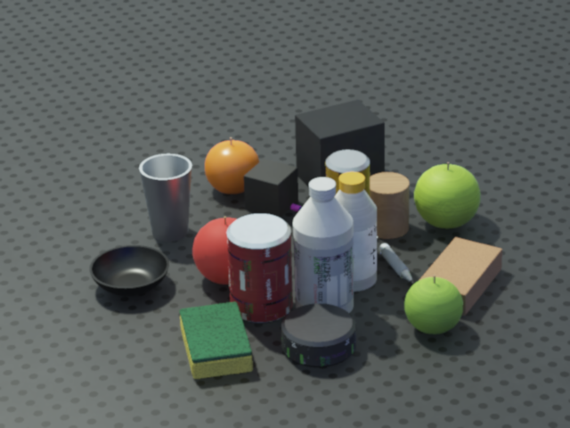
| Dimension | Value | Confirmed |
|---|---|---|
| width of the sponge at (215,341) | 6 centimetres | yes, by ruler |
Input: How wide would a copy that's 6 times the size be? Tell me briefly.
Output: That would be 36 centimetres.
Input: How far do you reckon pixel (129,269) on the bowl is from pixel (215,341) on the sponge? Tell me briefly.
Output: It comes to 19 centimetres.
